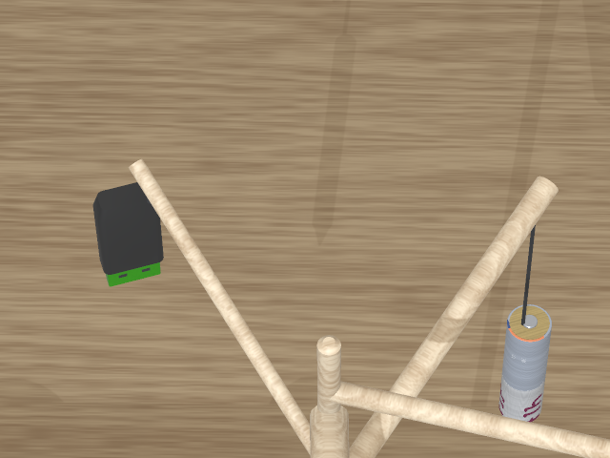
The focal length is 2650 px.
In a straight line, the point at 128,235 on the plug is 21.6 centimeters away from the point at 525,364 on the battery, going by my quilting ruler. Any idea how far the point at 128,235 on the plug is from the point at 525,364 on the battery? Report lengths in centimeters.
The segment joining the point at 128,235 on the plug and the point at 525,364 on the battery has a length of 21.6 cm.
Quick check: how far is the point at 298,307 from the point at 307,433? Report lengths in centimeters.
Going straight from the point at 298,307 to the point at 307,433 covers 139.6 cm.
